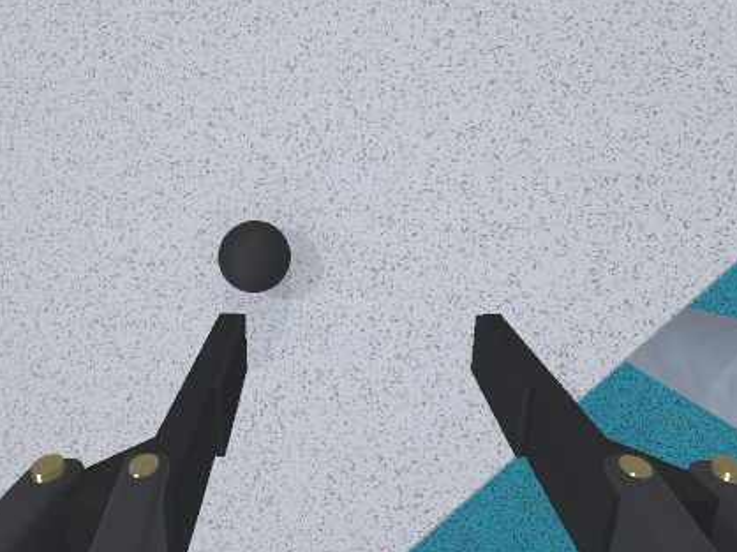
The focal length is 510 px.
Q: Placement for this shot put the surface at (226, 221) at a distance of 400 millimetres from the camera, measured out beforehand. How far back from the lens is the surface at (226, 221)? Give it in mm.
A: 400 millimetres
